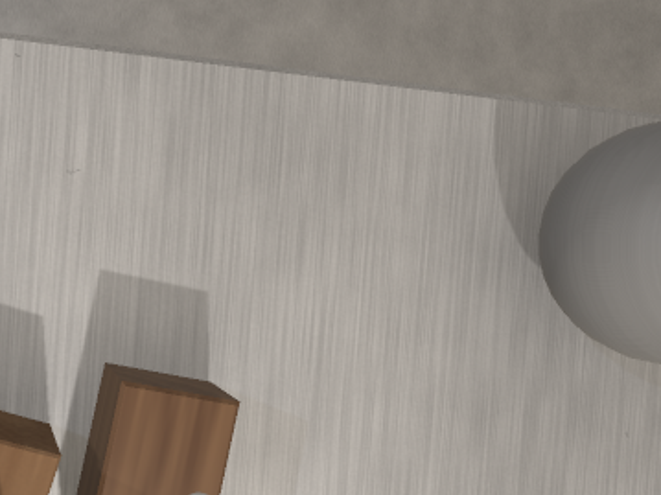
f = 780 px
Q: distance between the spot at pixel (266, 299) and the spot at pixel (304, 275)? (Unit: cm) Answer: 1.3 centimeters
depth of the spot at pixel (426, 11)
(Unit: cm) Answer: 93.4 centimeters
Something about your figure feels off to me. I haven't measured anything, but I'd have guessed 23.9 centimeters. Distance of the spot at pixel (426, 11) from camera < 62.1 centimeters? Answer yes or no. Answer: no
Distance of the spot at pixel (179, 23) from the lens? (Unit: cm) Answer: 81 centimeters
